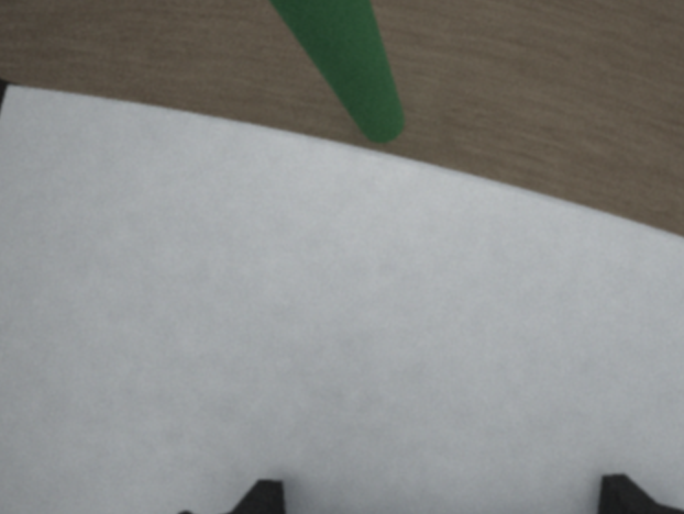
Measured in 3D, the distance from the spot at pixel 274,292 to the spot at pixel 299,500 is 74 mm.
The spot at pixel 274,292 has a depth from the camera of 179 mm.
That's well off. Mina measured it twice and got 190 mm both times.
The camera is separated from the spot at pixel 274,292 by 190 mm.
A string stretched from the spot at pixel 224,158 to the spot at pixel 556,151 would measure 980 mm.
